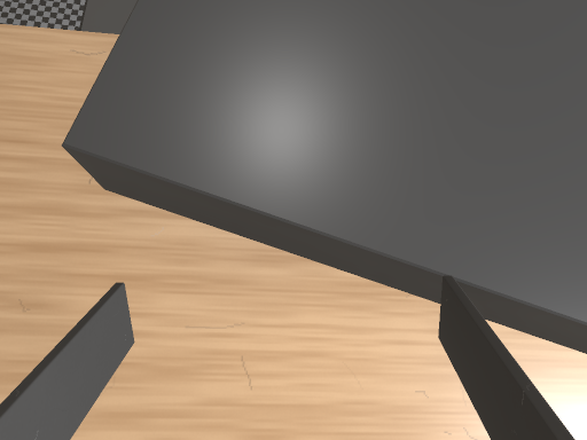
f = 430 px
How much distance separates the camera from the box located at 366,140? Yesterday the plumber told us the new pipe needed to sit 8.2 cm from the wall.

about 15.2 cm

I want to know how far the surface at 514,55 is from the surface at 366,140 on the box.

about 7.2 cm

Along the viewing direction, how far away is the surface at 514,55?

about 16.8 cm

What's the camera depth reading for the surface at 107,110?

about 14.4 cm

